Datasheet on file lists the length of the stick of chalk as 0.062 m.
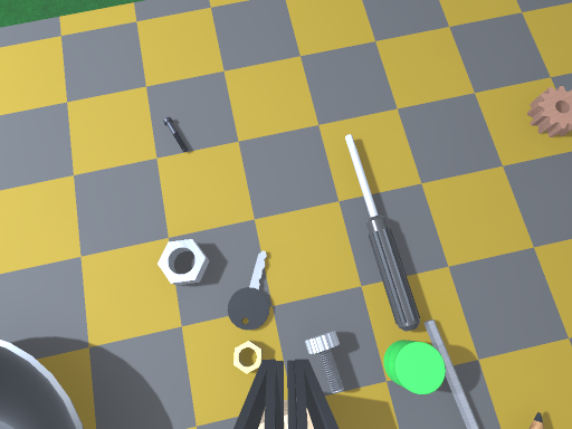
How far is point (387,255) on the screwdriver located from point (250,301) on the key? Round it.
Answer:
0.09 m
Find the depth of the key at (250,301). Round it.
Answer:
0.26 m
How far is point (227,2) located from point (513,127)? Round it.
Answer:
0.23 m
